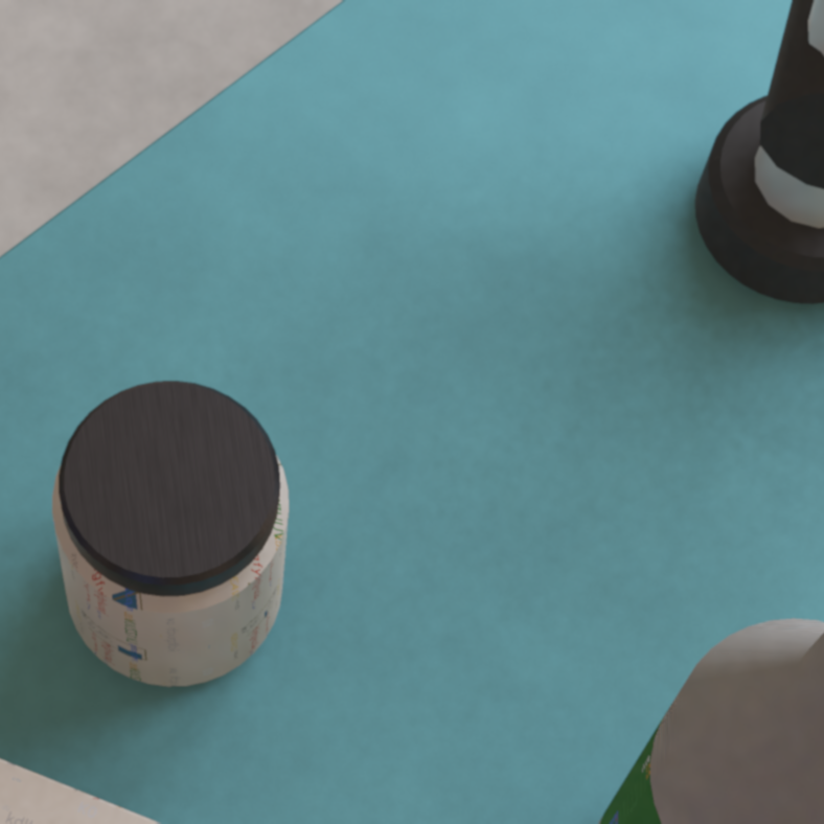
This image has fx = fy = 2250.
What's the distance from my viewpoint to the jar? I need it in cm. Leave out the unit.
74.7
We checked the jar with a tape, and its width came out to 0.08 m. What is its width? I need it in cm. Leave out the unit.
8
